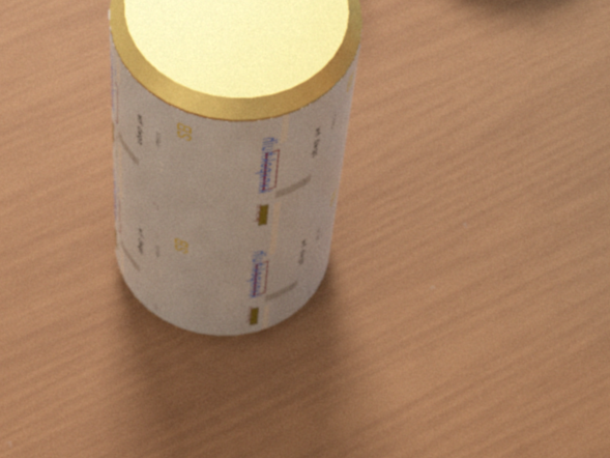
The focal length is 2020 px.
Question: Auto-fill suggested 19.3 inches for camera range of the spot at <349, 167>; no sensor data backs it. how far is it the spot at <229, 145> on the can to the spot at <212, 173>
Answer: That's roughly 0.6 inches.

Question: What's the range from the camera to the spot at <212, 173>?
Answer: Estimated at 20.9 inches.

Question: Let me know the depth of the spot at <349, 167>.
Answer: Somewhere near 25.4 inches.

